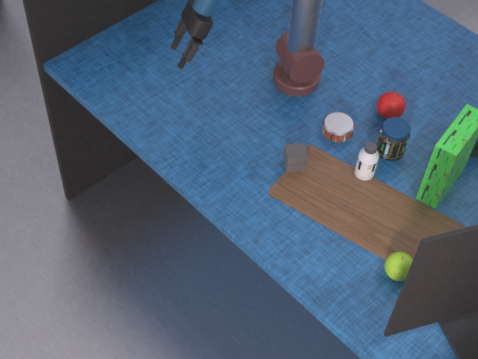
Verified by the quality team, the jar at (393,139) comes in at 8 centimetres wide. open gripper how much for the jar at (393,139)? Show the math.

Physical span = 8.0 cm (as stated)
Answer: 8.0 cm
